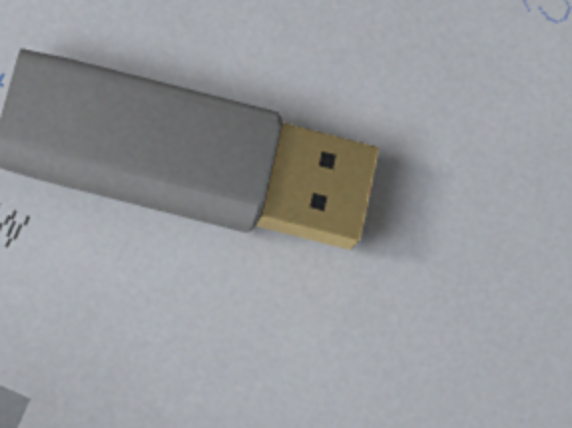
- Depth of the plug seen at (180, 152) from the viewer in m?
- 0.173 m.
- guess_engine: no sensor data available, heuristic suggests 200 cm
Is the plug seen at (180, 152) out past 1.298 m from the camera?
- No.
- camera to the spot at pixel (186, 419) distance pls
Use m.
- 0.172 m.
